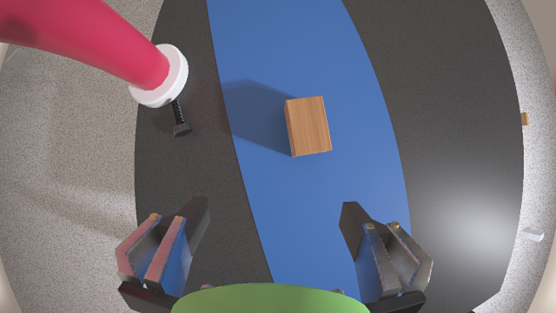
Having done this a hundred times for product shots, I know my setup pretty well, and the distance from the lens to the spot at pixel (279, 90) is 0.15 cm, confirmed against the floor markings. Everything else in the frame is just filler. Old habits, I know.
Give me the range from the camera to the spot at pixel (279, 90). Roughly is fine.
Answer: Roughly 25 cm. The 0.15 cm figure must have the wrong number or unit.
